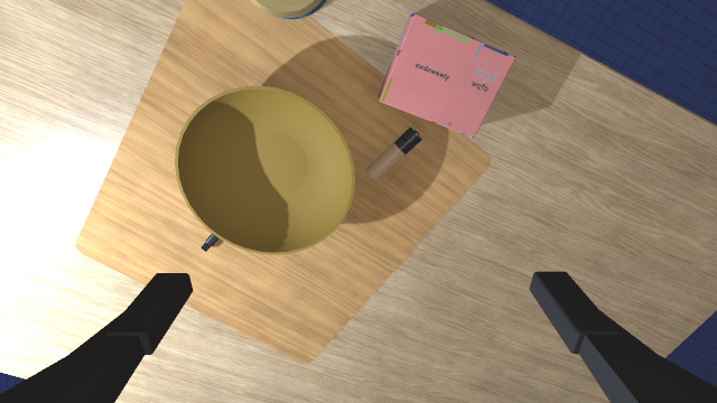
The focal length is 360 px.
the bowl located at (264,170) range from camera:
39.6cm.
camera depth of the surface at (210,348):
51cm.
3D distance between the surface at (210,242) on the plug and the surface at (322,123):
20cm.
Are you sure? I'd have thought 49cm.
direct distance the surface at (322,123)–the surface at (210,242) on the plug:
20cm.
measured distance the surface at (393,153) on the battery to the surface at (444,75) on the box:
9.1cm.
